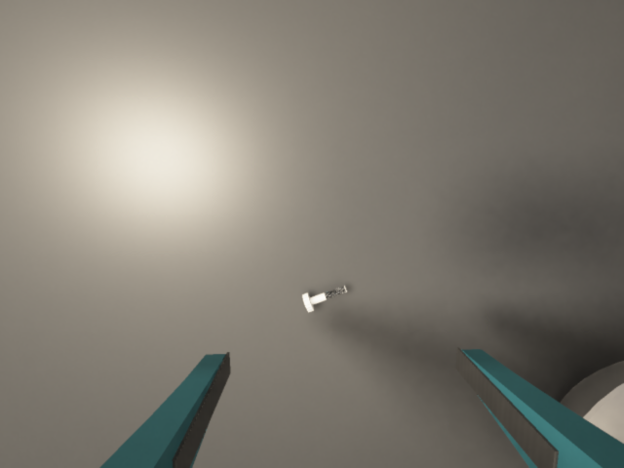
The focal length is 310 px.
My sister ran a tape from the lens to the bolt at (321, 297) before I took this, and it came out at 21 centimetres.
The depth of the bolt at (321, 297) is 21 centimetres.
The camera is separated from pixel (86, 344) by 22 centimetres.
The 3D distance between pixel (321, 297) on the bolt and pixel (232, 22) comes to 18 centimetres.
